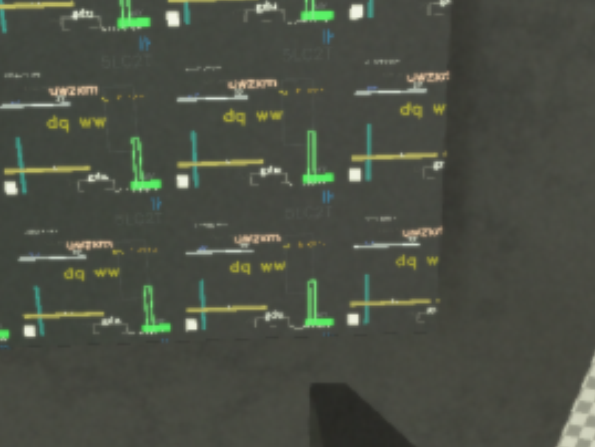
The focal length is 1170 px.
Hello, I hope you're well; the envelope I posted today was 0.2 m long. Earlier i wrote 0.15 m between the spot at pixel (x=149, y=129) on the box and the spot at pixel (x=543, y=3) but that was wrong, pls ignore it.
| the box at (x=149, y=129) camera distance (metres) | 0.387 |
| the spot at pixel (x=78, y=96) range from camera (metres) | 0.38 |
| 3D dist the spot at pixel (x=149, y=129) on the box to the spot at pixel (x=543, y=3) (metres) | 0.146 |
